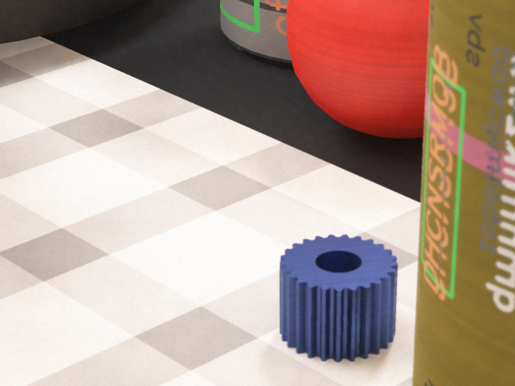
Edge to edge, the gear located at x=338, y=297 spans 25 millimeters.
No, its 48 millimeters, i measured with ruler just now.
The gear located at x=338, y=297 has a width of 48 millimeters.
